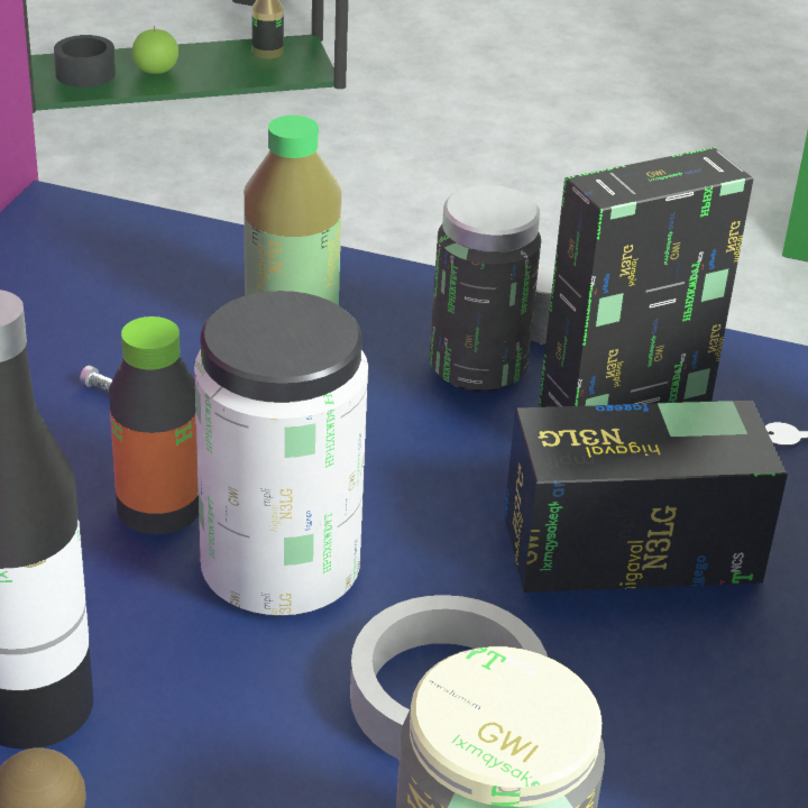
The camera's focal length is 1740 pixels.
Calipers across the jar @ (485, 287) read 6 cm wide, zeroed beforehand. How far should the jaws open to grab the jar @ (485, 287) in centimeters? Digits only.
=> 6
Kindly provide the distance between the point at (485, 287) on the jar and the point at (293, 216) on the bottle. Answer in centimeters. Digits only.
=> 12.3
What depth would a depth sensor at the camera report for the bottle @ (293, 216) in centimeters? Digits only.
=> 104.2
